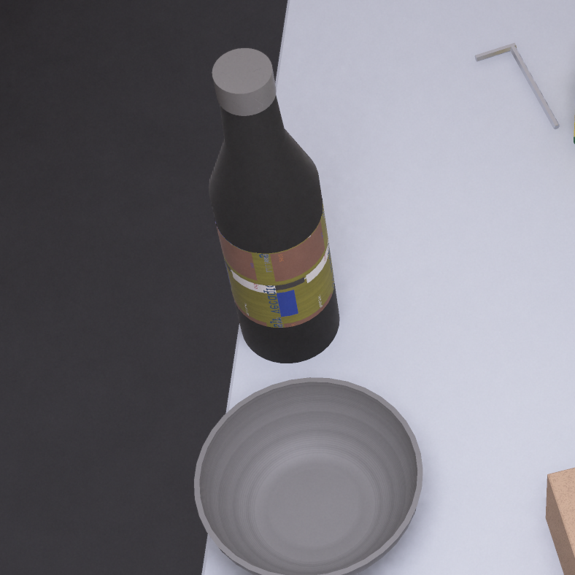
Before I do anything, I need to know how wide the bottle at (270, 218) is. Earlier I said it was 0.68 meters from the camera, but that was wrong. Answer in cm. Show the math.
Depth ≈ 93.9 cm
Endpoints: (214, 213), (321, 197)
Size in the image = sqrt((321 - 214)^2 + (213 - 197)^2) = 108 px
Focal length ≈ 1750 px
True size = depth * size in the image / focal length = 93.9 * 108 / 1750 = 5.8 cm
